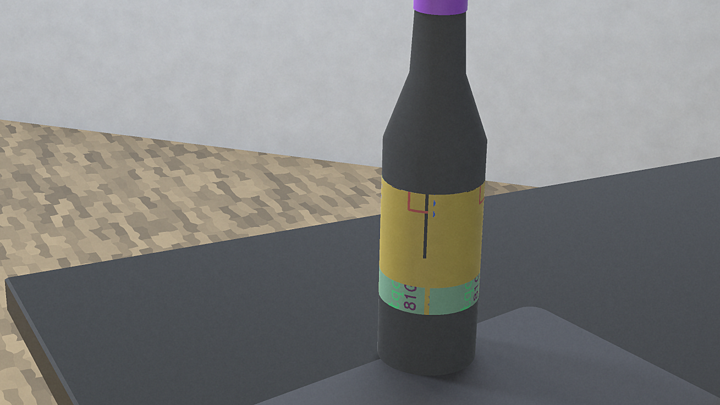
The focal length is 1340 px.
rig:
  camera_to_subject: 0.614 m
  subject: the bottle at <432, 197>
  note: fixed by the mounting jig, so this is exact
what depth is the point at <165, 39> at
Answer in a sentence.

That's 2.952 m.

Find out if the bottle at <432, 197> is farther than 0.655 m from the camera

No.

